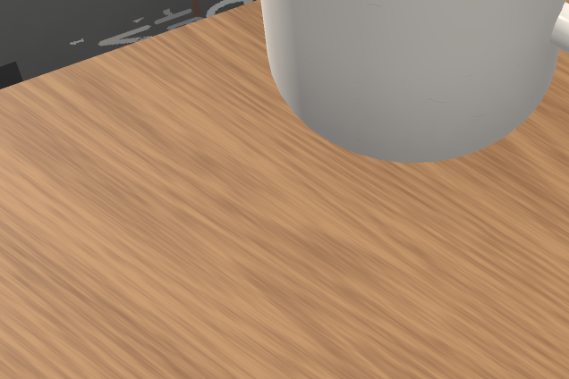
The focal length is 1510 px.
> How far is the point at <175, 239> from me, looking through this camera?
roughly 341 millimeters
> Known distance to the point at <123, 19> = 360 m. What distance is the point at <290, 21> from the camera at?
roughly 323 millimeters
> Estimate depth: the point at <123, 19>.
That 360 m doesn't fit this picture. I'd estimate 360 millimeters.
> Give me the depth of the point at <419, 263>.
roughly 334 millimeters
